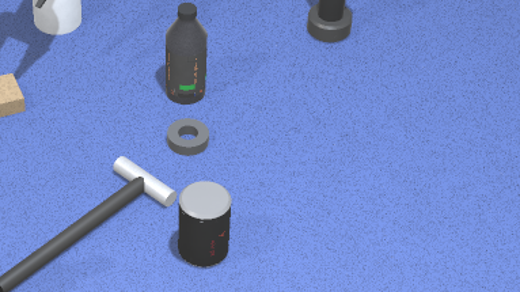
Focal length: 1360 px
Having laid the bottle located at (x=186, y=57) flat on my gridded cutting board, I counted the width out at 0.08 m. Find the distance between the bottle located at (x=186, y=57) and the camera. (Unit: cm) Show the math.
Physical size ≈ 8.0 cm (as stated)
Opposite edges: (166, 53), (205, 53)
Size in pixels = 205 - 166 = 39 px
Depth = focal length * physical size / size in pixels = 1360 * 8.0 / 39 = 279.0 cm
